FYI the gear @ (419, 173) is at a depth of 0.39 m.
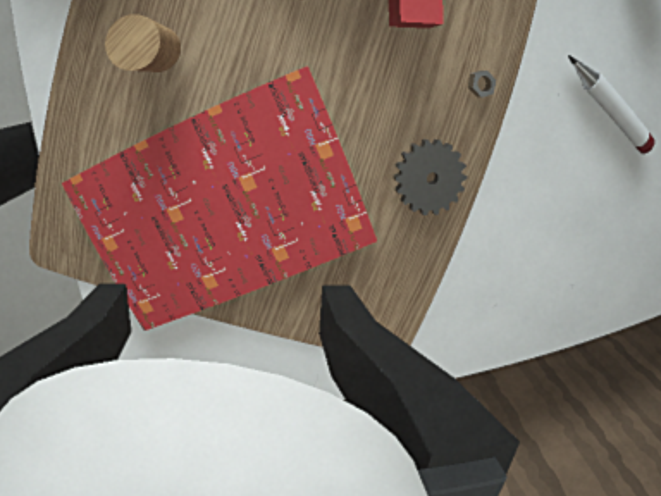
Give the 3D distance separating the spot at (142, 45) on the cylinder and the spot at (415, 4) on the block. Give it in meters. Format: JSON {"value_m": 0.21}
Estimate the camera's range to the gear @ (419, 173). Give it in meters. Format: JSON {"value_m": 0.39}
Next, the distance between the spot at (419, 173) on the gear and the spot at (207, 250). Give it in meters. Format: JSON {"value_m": 0.2}
